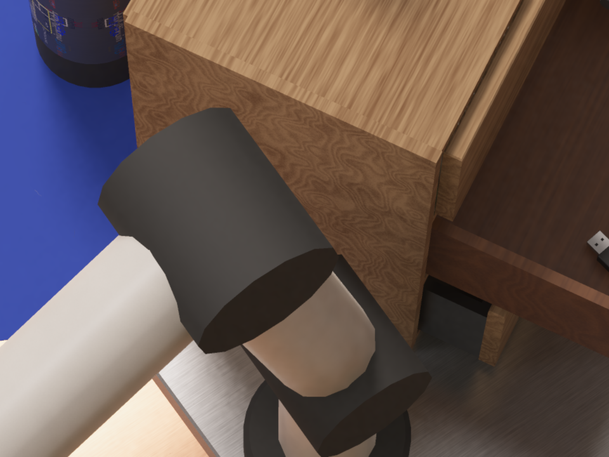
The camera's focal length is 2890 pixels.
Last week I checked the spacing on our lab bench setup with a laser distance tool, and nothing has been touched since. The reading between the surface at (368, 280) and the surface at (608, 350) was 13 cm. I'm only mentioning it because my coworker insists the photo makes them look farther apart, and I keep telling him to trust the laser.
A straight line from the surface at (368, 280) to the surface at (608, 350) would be 13 cm long.
